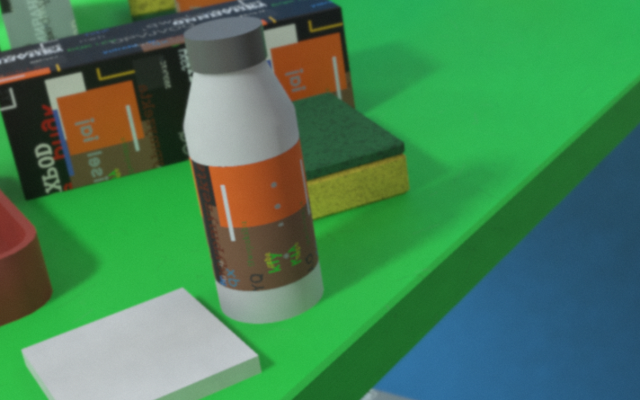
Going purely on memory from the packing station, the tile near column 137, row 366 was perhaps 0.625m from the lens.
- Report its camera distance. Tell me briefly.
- About 0.406m.
